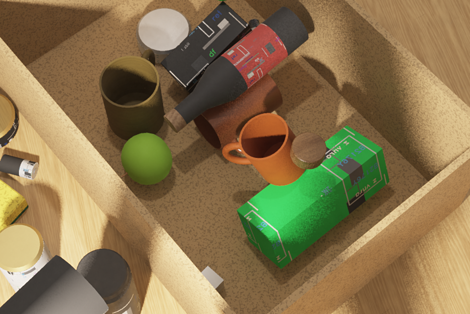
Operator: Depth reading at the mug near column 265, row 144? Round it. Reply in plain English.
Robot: Seen from the camera, the mug near column 265, row 144 lies at a depth of 1.3 m.
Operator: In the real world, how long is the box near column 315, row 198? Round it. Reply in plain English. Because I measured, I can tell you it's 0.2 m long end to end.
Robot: The longest visible dimension of the box near column 315, row 198 is 0.2 m.
